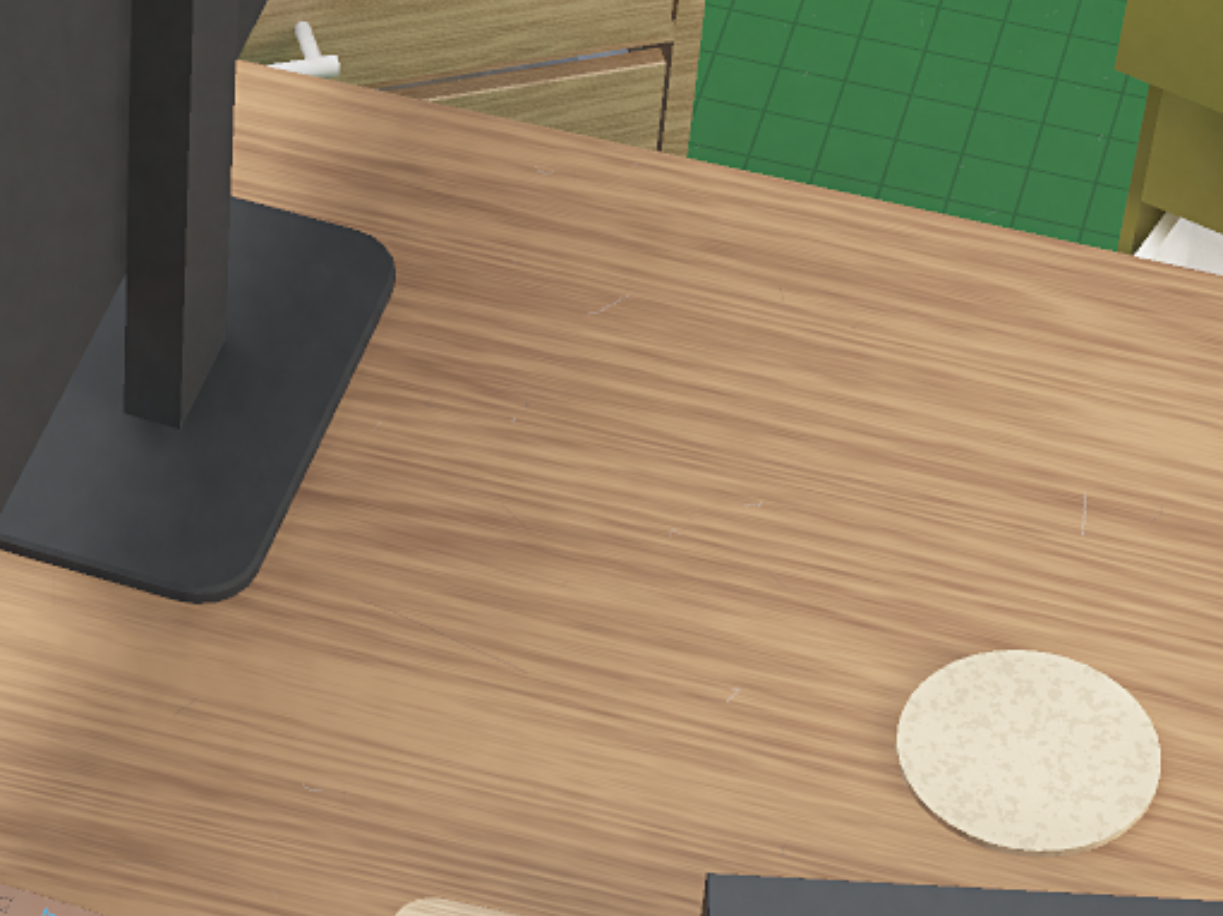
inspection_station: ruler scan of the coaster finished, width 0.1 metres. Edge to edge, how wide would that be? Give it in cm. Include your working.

Physical size = 10.0 cm (given)
No estimate is needed, so the answer is 10.0 cm.
